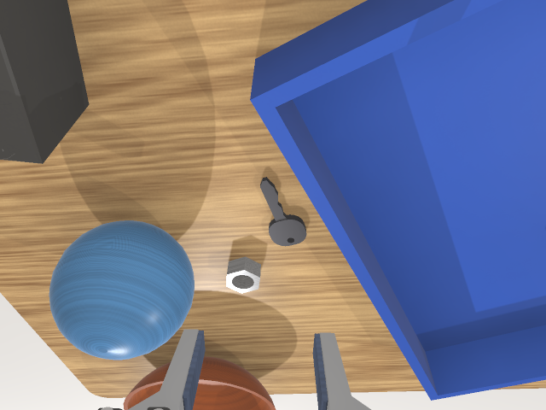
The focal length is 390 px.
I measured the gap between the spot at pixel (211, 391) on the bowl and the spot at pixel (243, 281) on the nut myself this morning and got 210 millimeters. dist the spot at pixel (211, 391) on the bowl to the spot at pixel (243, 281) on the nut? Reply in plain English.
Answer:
210 millimeters, going by the figure you gave.
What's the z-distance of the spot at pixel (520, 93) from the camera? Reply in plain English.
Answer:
It's 209 millimeters away.
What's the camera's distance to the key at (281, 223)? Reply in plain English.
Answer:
That's 274 millimeters.
